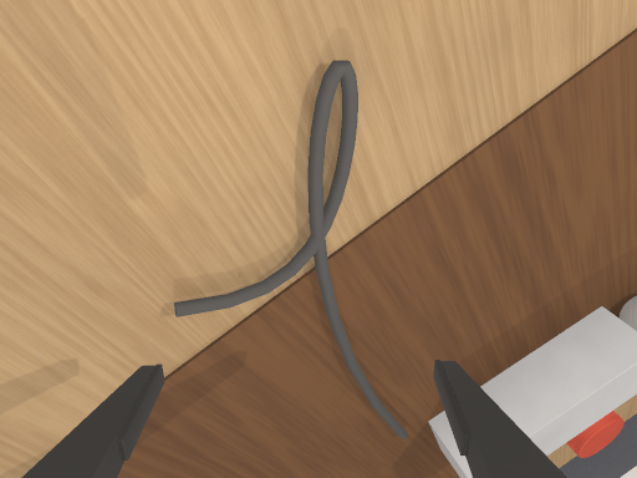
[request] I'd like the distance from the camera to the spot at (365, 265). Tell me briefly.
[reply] Maybe 20.4 cm.
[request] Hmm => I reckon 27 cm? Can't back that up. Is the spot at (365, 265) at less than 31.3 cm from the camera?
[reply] Yep
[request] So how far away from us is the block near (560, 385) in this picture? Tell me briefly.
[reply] 29 cm from the camera.
